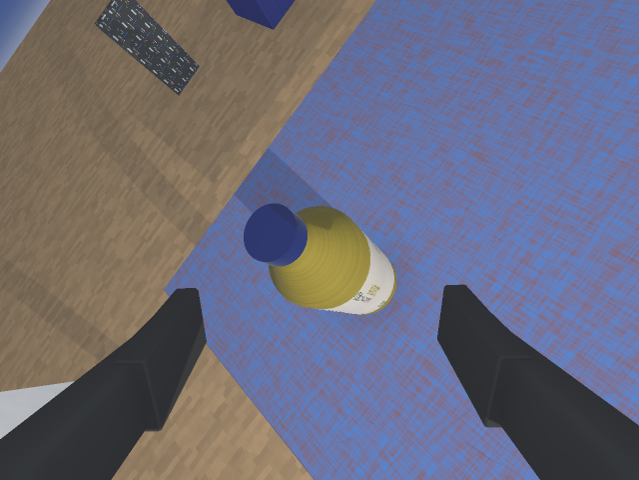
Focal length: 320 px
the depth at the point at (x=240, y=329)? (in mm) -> 360mm
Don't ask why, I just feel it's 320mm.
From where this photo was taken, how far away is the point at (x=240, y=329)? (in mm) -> 360mm
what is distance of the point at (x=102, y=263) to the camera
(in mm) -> 1907mm
